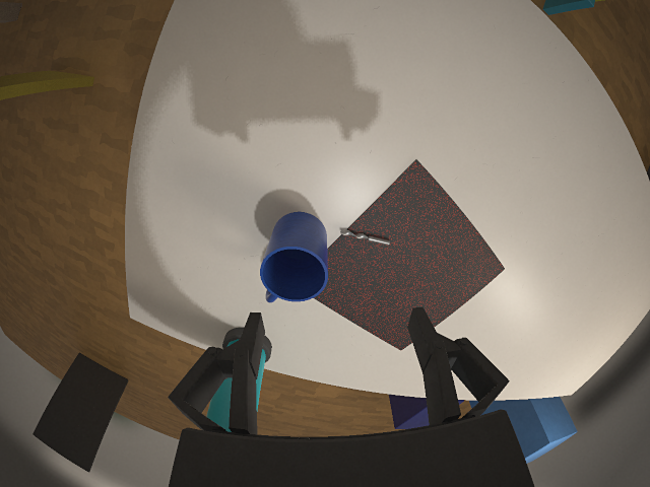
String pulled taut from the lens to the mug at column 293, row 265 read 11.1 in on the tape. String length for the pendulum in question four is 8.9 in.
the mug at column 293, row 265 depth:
11.1 in
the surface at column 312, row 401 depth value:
64.3 in
